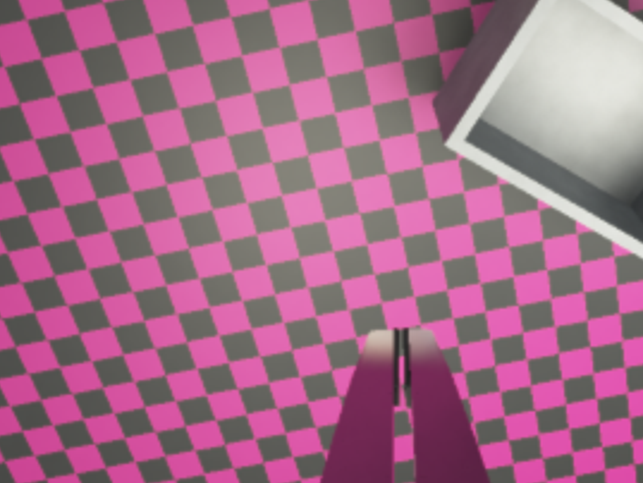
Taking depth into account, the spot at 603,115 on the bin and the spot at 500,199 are 9 cm apart.
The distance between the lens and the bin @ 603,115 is 55.2 cm.
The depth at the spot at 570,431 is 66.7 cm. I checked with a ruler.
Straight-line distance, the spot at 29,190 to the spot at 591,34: 39 cm.
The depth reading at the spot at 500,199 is 58.1 cm.
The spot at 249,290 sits 61.9 cm from the camera.
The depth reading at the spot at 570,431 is 66.7 cm.
